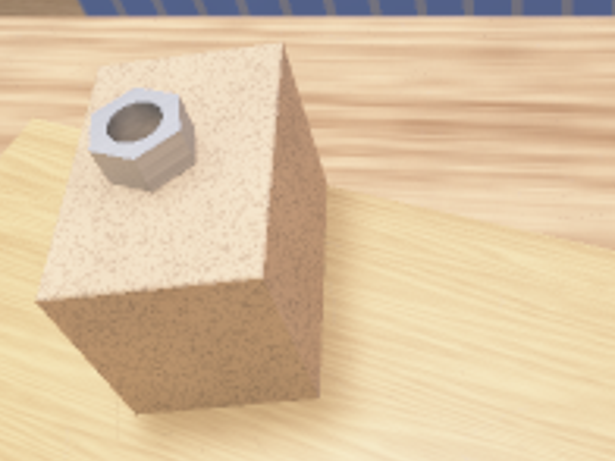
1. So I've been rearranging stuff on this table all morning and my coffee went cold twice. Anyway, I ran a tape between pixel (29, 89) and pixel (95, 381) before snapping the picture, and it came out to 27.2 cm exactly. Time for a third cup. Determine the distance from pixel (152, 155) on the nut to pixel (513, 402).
~20.6 cm
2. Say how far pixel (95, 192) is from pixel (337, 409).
~15.6 cm
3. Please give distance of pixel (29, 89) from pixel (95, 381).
27.2 cm
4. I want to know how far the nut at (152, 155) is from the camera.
~37.9 cm
